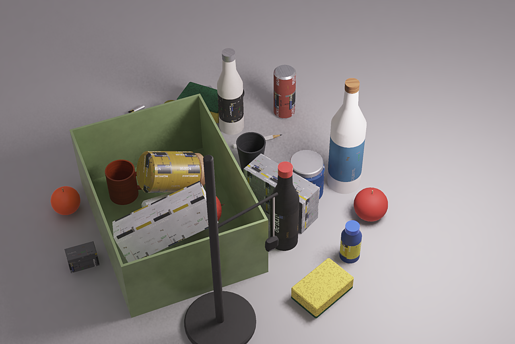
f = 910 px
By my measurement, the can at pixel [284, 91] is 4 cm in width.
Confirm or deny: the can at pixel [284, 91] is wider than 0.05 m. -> No
